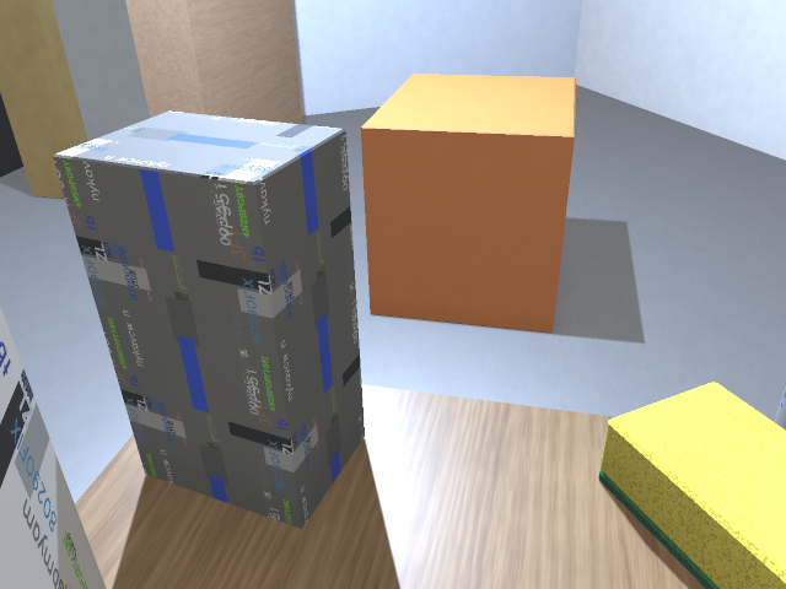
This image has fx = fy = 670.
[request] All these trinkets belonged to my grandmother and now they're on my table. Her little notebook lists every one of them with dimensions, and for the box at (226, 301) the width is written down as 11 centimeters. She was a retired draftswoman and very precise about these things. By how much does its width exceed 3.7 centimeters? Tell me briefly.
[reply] Going by the figure you gave, it's 7.3 centimeters.
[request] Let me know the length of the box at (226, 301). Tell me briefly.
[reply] 17.6 centimeters end to end.
